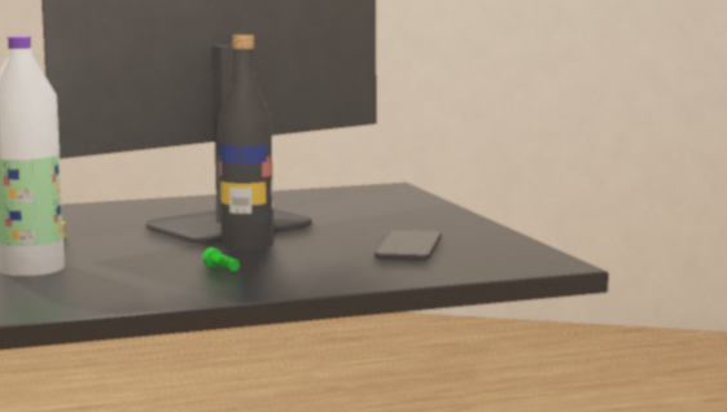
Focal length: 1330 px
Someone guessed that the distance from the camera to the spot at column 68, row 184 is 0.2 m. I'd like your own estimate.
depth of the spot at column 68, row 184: 4.6 m.
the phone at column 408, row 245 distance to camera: 1.9 m.
